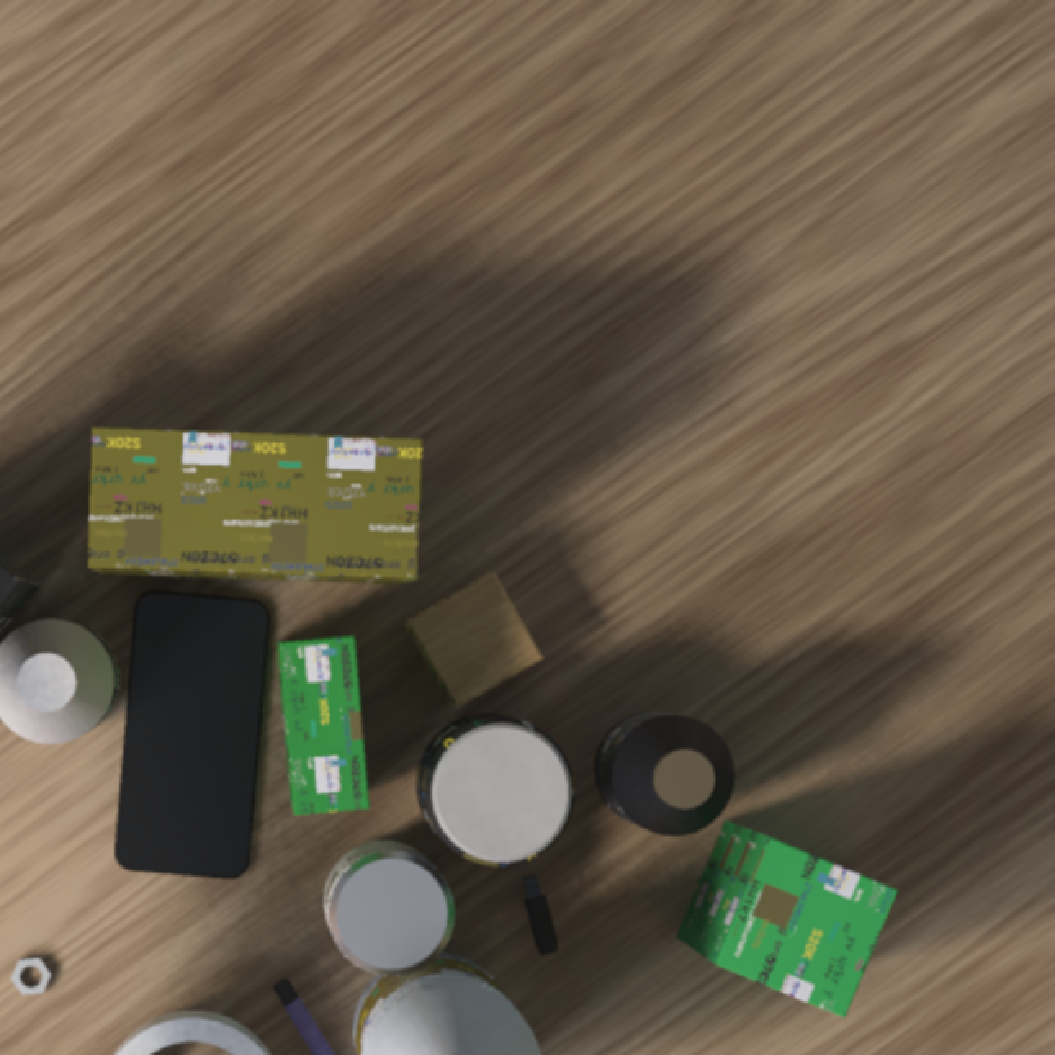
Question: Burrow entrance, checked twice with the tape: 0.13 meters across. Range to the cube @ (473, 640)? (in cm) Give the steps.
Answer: Actual span: about 5.4 cm
Opposite edges: (429, 665), (517, 614)
Apparent span = sqrt((517 - 429)^2 + (665 - 614)^2) = 102 px
Focal length: about 4240 px
Depth = focal length * actual span / apparent span = 4240 * 5.4 / 102 = 224.5 cm
